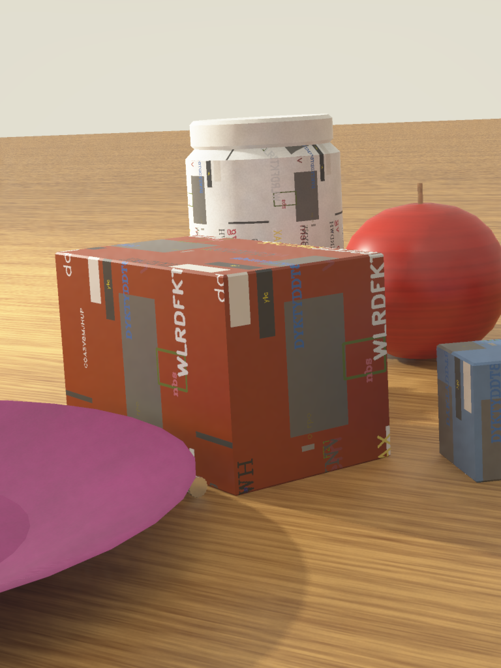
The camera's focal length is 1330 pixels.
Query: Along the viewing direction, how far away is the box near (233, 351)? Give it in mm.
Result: around 445 mm
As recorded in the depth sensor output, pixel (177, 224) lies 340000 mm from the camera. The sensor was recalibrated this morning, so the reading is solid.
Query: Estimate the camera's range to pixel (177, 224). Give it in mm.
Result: Roughly 1458 mm. The 340000 mm figure must have the wrong number or unit.
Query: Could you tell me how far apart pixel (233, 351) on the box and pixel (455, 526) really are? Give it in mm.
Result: around 94 mm
